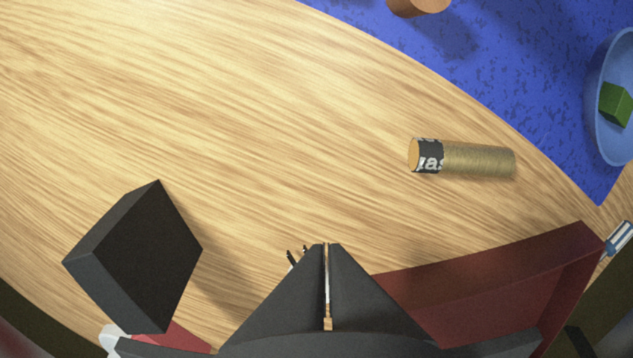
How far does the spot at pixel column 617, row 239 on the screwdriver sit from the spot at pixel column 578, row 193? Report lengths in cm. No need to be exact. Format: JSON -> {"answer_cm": 12}
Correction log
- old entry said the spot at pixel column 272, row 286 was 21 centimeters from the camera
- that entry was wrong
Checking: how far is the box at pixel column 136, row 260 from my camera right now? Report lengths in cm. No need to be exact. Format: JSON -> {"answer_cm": 14}
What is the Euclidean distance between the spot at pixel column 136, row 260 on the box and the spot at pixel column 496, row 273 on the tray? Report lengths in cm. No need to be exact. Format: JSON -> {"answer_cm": 25}
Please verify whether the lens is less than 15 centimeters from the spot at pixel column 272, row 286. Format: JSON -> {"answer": false}
